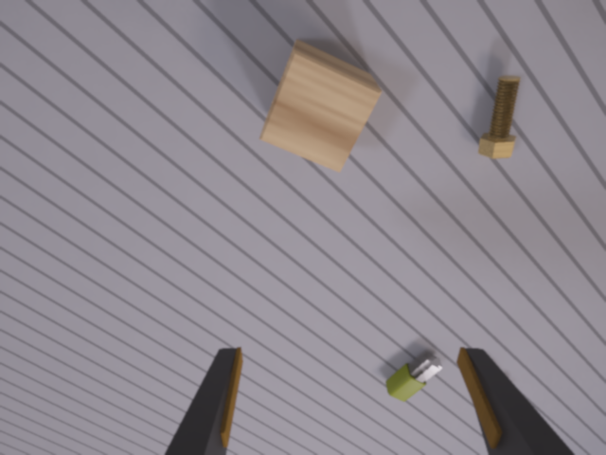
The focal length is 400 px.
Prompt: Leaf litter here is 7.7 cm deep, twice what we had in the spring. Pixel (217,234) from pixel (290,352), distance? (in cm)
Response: 9

